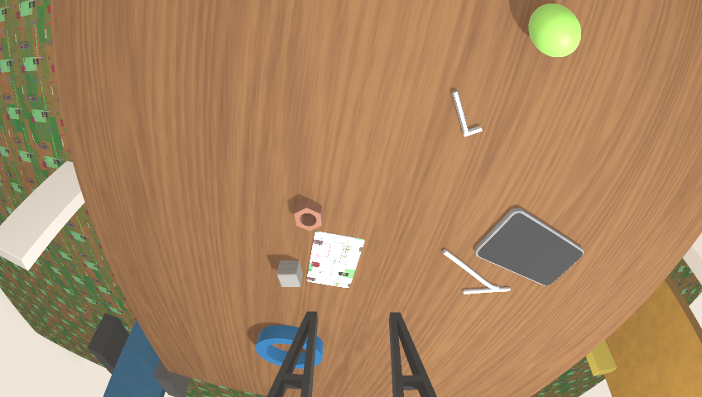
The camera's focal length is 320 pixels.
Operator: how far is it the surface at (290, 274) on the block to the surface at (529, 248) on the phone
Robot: 11 inches
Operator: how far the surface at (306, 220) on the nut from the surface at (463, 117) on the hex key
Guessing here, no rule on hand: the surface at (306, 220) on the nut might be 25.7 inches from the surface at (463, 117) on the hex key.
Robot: 7.1 inches
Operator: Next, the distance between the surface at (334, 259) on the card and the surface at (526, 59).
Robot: 11.2 inches
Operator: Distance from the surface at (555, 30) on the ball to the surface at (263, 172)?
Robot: 10.8 inches
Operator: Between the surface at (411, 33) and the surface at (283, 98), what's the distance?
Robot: 4.5 inches
